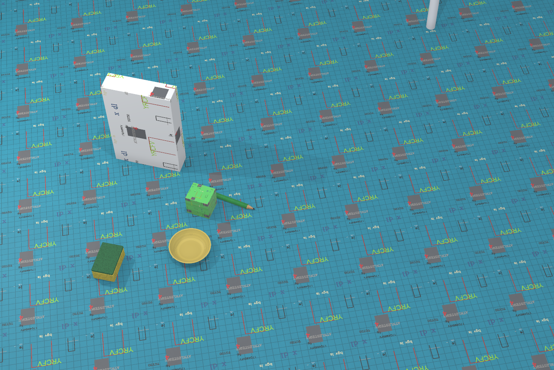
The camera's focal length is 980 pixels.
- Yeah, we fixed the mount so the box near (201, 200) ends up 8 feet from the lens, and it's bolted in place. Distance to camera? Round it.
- 8 feet
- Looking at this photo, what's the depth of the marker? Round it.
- 8 feet
